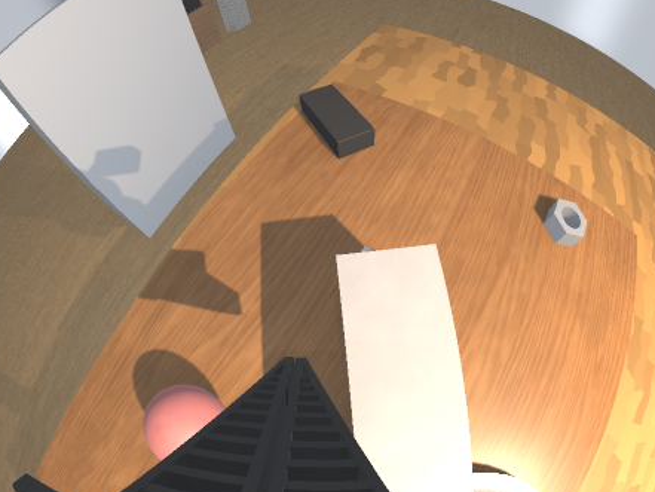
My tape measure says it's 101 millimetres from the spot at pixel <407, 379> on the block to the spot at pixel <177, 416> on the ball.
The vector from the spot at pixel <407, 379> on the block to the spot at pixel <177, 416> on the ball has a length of 101 millimetres.
